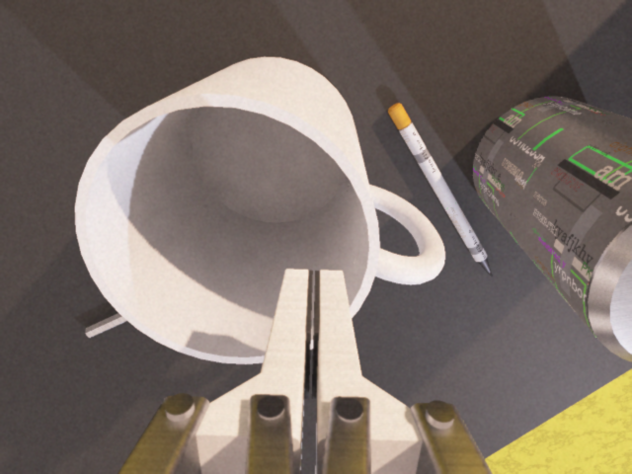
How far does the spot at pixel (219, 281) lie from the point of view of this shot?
183 mm
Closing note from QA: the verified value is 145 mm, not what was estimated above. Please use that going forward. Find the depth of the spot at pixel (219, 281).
145 mm
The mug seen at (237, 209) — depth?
191 mm
